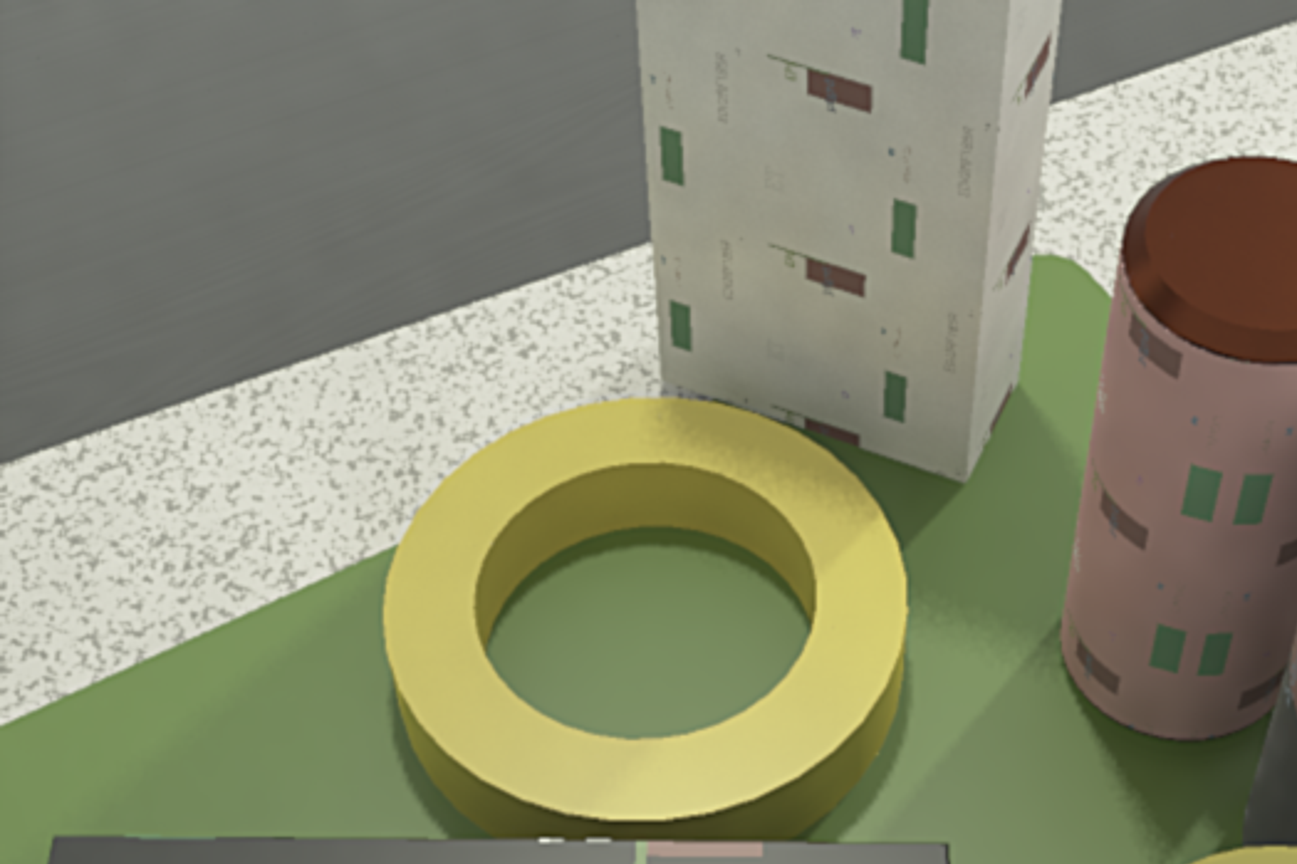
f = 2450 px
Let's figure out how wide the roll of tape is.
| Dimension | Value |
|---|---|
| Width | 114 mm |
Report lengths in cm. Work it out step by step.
True size ~ 11.4 cm (your figure)
Answer: 11.4 cm
